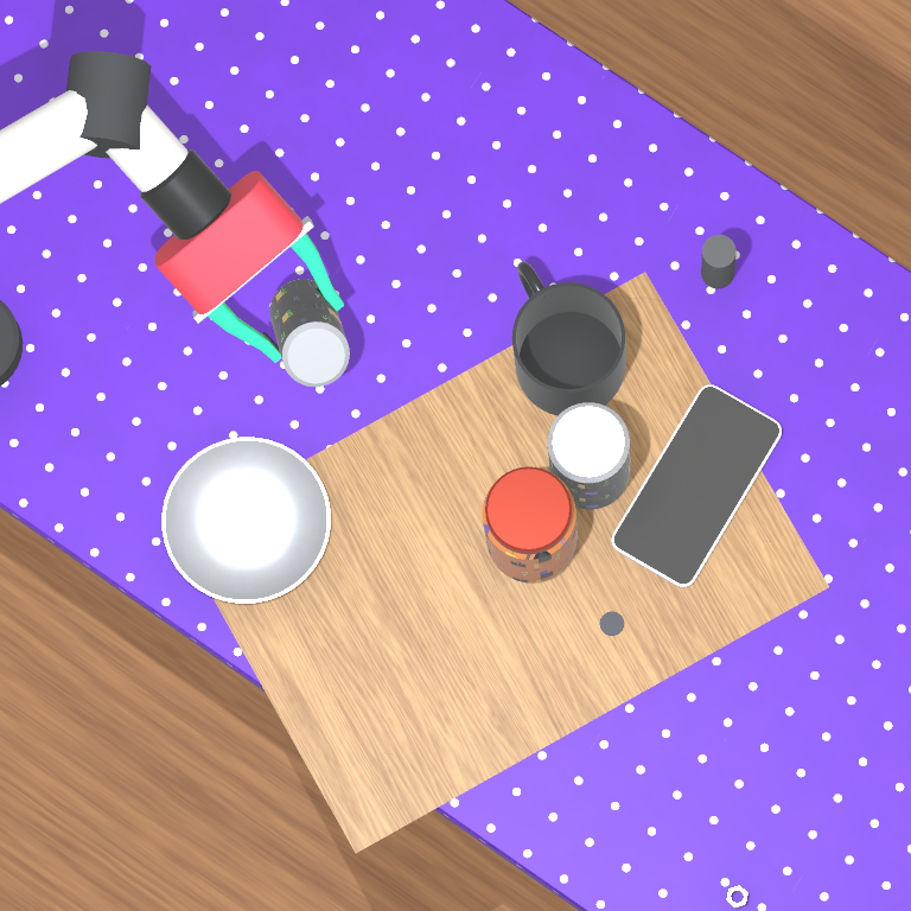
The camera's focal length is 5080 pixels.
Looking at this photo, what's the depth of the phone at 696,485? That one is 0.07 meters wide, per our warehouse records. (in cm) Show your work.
Actual size = 7.0 cm (from the question)
Edge pixels: (656, 461), (736, 509)
Apparent size = √((736 − 656)² + (509 − 461)²) = 93 px
Distance from the camera = focal length × actual size / apparent size = 5080 × 7.0 / 93 = 382.4 cm
